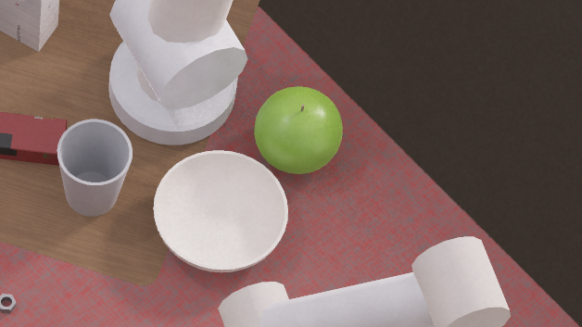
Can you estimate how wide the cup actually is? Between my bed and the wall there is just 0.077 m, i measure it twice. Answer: ~0.06 m
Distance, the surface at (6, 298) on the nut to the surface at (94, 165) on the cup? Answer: ~0.16 m
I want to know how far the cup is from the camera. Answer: ~3.42 m
